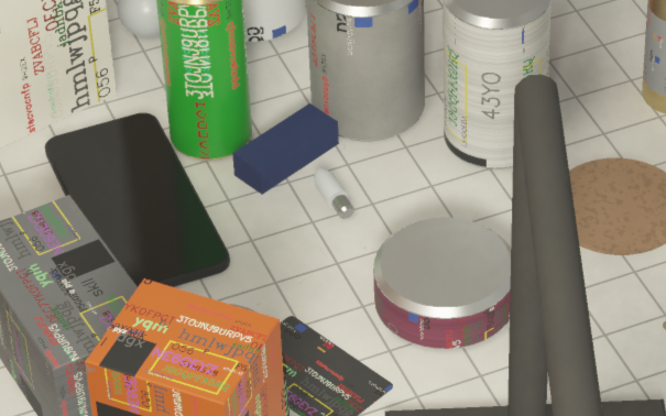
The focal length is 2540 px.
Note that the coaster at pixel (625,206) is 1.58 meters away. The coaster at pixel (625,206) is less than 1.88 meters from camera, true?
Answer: Yes
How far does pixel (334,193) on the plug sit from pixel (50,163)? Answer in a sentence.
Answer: The straight-line distance between pixel (334,193) on the plug and pixel (50,163) is 0.19 meters.
